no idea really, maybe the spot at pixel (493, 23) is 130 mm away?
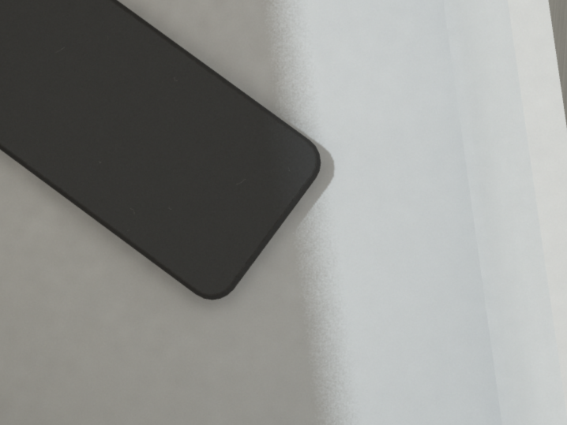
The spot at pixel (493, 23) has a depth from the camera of 556 mm.
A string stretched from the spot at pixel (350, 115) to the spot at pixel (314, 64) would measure 25 mm.
